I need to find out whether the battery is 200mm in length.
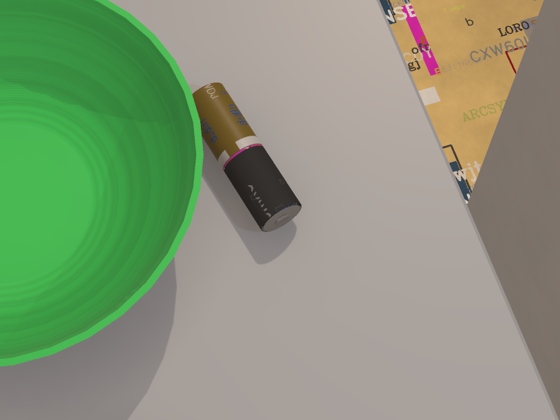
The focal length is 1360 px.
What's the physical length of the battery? About 73mm.
